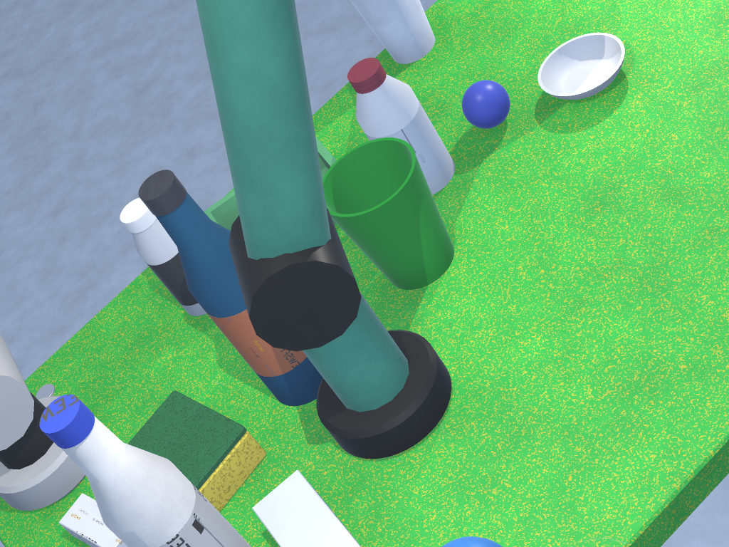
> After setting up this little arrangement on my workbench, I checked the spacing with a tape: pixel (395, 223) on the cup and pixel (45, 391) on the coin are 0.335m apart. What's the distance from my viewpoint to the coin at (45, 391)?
About 1.091m.
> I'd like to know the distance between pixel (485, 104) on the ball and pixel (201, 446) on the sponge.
About 0.325m.
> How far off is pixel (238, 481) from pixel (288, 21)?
About 0.341m.
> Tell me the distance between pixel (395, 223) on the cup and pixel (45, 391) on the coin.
0.335m.
